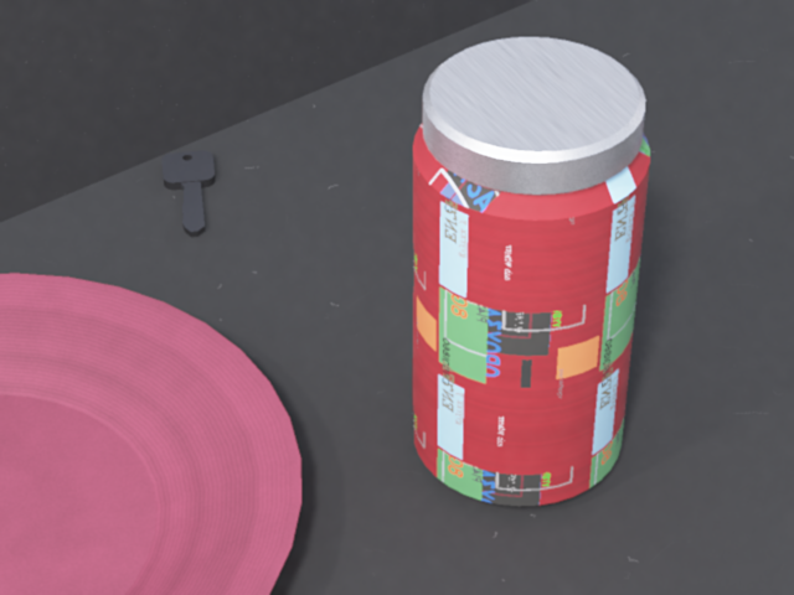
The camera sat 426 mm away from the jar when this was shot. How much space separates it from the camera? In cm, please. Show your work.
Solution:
Depth = 42.6 cm (as stated)
So the depth is 42.6 cm.
